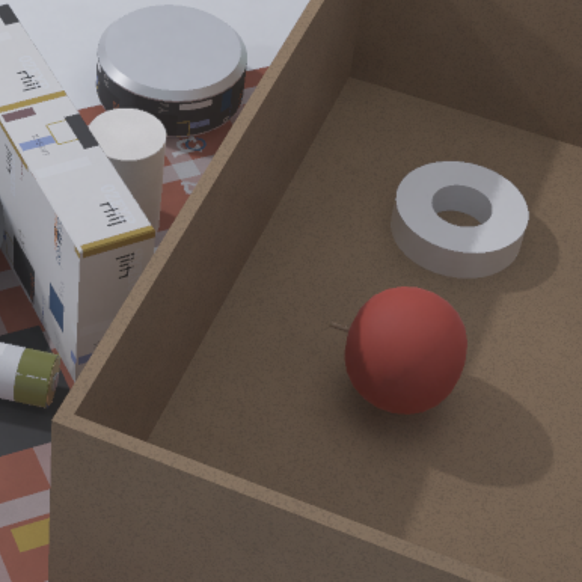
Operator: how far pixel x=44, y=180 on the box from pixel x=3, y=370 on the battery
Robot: 3.6 inches
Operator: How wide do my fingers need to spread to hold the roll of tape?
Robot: 2.7 inches
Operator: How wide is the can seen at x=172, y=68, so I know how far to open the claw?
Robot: 3.3 inches
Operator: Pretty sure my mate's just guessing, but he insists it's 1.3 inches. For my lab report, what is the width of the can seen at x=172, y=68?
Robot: 3.3 inches
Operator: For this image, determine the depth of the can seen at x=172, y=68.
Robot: 37.7 inches
